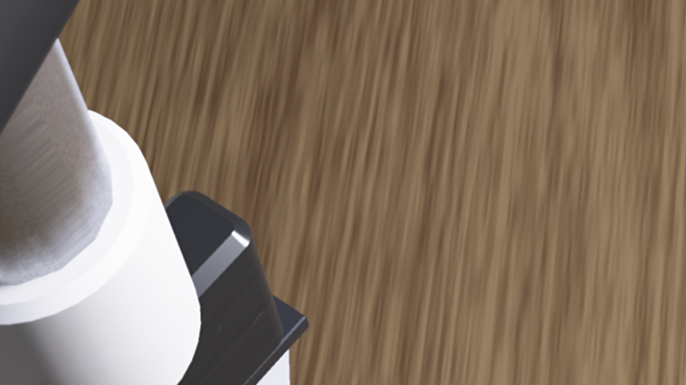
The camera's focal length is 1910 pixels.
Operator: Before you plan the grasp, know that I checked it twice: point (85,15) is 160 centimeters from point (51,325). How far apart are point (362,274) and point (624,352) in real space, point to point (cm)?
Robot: 28.3
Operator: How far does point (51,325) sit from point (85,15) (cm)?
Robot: 160
